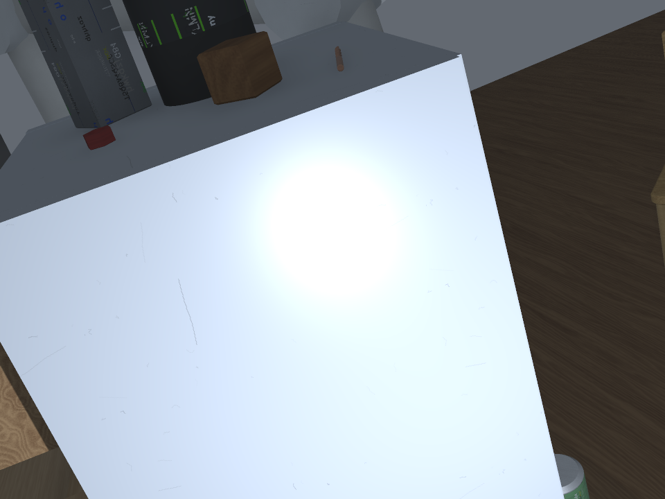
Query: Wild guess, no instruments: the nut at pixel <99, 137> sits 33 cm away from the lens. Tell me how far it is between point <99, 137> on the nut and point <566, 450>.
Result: 194.6 cm
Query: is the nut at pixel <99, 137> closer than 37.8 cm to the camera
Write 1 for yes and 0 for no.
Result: 0
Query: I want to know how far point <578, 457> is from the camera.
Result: 208 cm
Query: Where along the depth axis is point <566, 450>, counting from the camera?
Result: 211.6 cm
